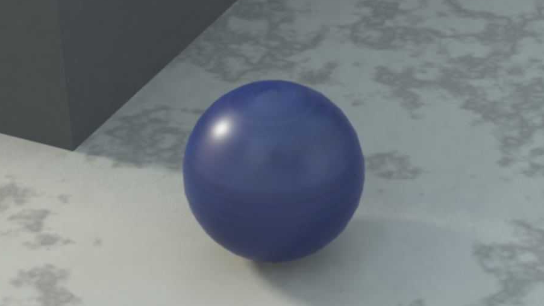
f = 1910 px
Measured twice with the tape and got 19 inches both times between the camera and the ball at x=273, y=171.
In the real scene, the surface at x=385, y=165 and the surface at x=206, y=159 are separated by 3.1 inches, point to point.
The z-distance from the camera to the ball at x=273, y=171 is 19 inches.
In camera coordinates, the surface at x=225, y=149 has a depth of 19.2 inches.
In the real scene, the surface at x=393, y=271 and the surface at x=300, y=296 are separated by 1 inch, point to point.
